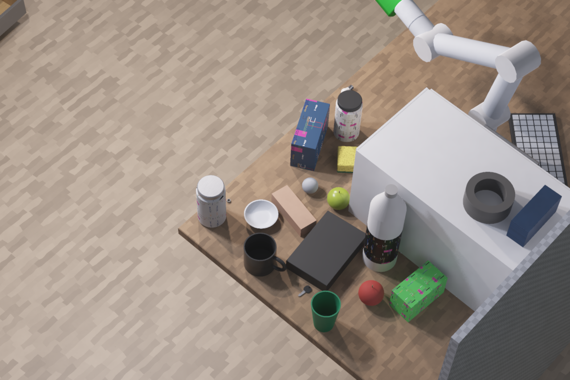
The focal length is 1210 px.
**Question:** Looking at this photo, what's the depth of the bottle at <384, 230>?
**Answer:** 2.91 m

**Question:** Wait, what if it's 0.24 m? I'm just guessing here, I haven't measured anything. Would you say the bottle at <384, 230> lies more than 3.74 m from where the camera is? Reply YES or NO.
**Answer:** NO

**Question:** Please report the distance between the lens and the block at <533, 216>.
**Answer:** 2.77 m

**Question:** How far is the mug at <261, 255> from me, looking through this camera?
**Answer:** 3.09 m

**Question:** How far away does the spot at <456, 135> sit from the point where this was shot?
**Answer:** 2.98 m

